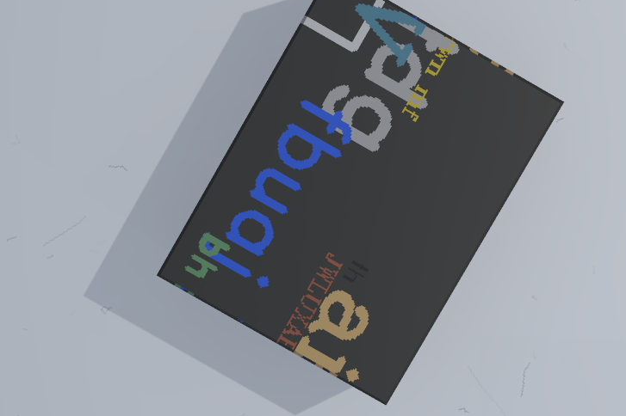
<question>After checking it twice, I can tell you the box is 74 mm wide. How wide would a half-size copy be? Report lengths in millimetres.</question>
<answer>37 mm</answer>
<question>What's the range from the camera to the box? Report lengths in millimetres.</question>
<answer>260 mm</answer>
